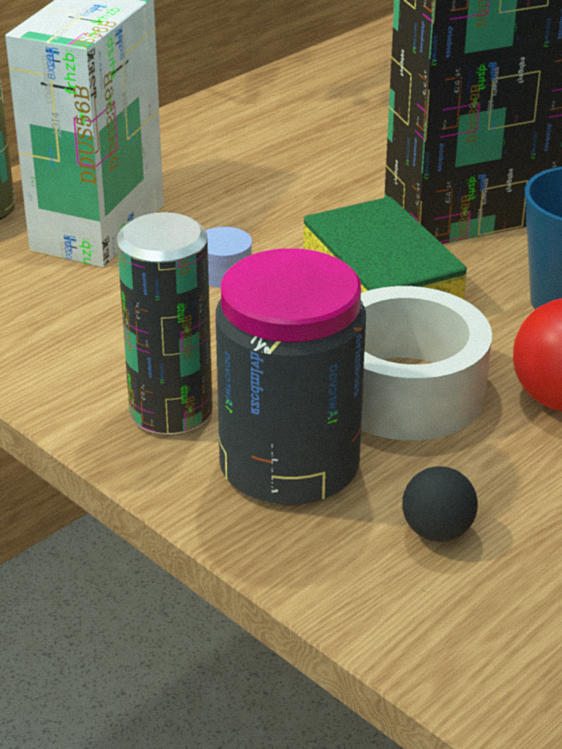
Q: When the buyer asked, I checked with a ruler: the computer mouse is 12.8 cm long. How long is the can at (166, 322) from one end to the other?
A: 13.9 cm.
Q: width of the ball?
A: 4.2 cm.
